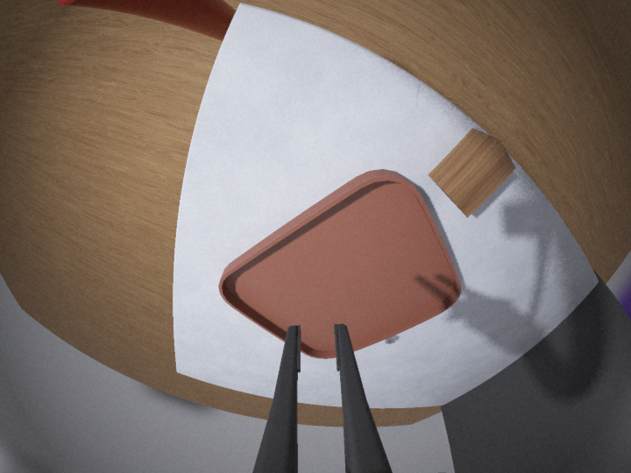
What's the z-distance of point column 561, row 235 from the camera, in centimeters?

24.2 centimeters.

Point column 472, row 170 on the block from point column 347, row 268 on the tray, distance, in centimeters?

15.9 centimeters.

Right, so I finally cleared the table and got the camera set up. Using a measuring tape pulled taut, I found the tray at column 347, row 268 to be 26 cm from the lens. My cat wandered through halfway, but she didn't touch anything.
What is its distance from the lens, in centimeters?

26 centimeters.

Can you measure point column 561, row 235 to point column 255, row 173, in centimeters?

42.3 centimeters.

